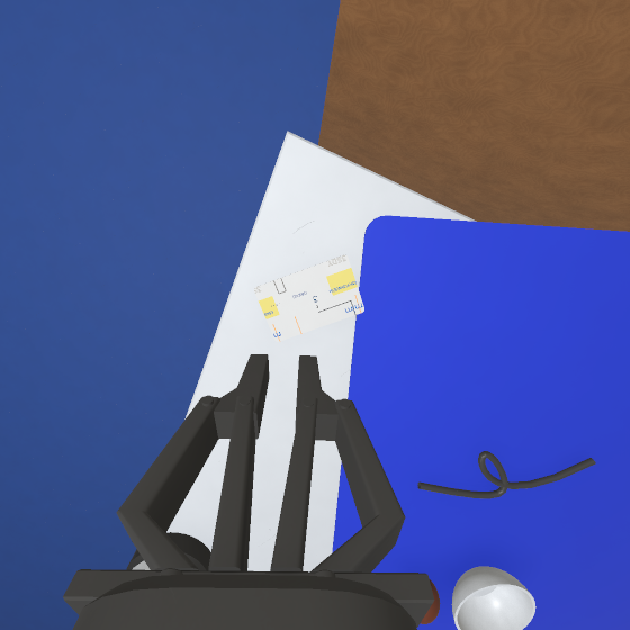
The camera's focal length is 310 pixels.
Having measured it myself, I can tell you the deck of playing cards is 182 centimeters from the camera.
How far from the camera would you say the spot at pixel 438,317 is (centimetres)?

It's 28 centimeters away.

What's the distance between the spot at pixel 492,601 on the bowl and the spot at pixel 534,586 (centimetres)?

The distance is about 5.8 centimeters.

